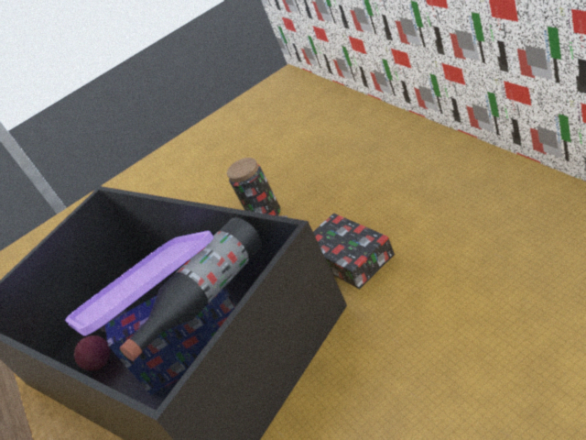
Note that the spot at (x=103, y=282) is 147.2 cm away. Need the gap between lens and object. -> 147.2 cm
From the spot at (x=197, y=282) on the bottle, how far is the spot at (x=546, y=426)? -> approx. 56.8 cm
